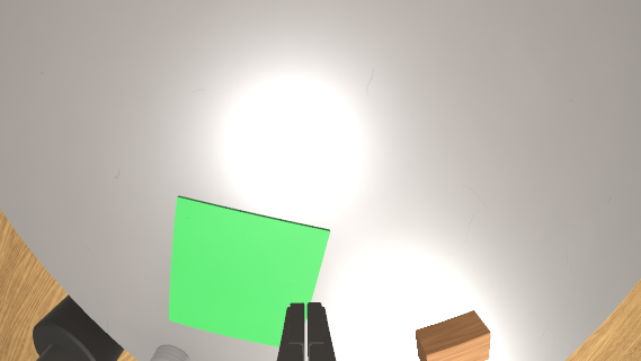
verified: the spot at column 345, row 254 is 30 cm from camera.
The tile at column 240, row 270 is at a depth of 29 cm.
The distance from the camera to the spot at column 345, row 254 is 30 cm.
